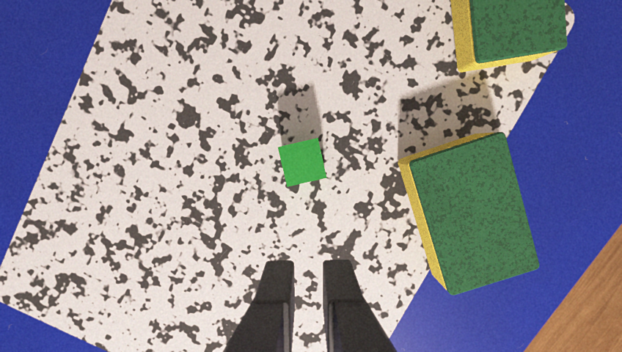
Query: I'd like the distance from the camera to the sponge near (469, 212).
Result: Depth: 214 mm.
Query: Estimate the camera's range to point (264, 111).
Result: Close to 241 mm.
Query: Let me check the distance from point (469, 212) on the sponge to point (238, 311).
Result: Around 211 mm, point to point.
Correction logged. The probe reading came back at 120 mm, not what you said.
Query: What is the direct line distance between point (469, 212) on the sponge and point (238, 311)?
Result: 120 mm
